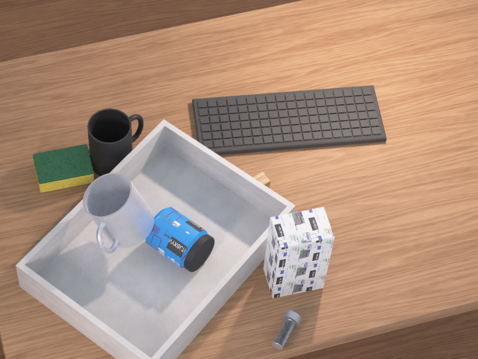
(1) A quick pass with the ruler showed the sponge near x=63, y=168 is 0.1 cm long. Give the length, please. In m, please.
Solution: That 0.1 cm doesn't fit this picture. I'd estimate 0.1 metres.
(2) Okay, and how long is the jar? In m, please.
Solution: Approx. 0.11 metres.
